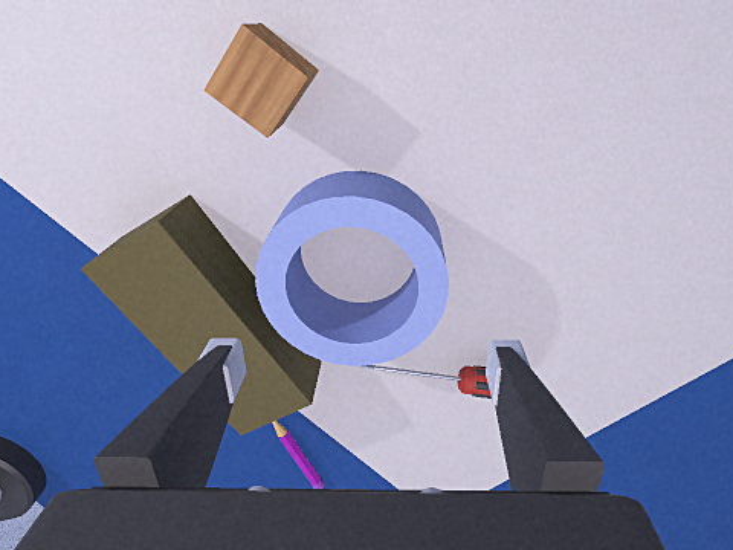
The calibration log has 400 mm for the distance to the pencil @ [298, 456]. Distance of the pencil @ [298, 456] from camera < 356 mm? no
